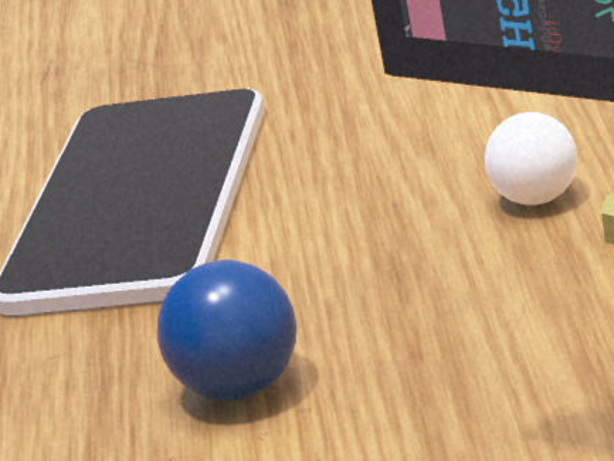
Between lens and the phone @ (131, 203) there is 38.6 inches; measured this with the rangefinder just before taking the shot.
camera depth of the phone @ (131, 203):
38.6 inches.
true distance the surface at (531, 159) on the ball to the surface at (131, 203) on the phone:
7.1 inches.
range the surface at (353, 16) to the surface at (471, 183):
8.6 inches.
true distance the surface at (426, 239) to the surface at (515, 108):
4.8 inches.
